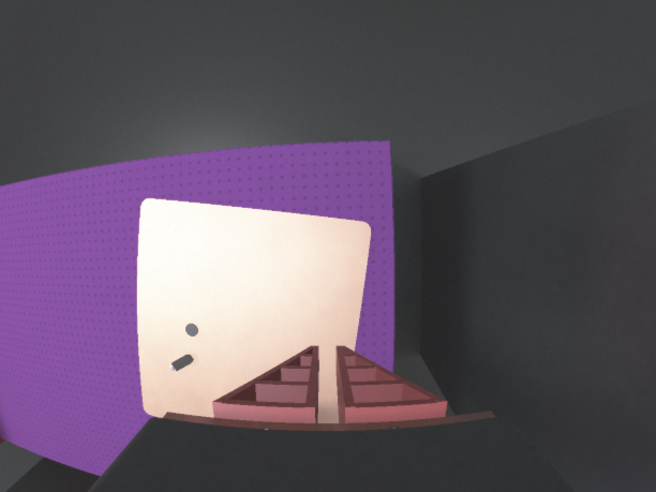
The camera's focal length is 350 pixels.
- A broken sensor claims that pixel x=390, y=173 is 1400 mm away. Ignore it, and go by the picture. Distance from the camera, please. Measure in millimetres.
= 452
